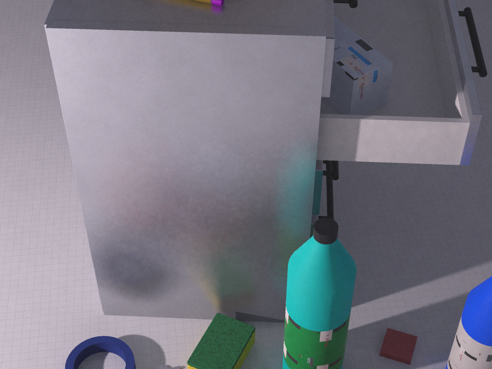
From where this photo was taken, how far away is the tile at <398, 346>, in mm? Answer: Around 1238 mm.
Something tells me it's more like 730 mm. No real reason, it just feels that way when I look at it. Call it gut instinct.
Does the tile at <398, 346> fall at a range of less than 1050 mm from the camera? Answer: No.
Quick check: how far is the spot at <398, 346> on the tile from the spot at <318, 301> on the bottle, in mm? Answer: Around 262 mm.
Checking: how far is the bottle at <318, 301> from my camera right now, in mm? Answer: Around 1037 mm.
